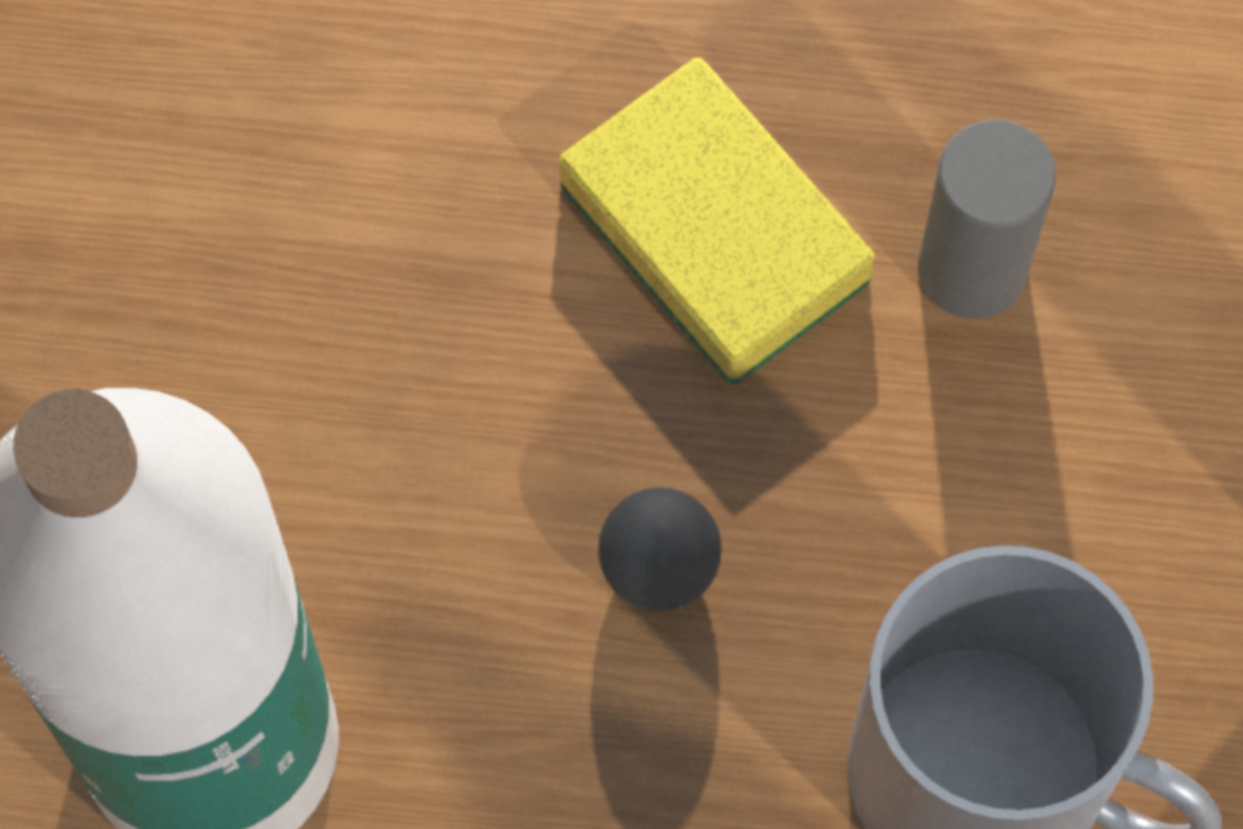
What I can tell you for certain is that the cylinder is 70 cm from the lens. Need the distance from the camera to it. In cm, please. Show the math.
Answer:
Distance from the camera ≈ 70.0 cm (given)
There's nothing to calculate: the depth is 70.0 cm.
